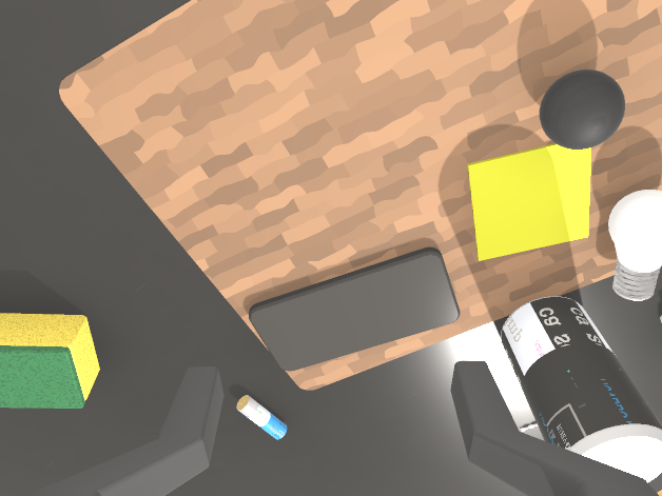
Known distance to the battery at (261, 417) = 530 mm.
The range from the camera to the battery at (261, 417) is 530 mm.
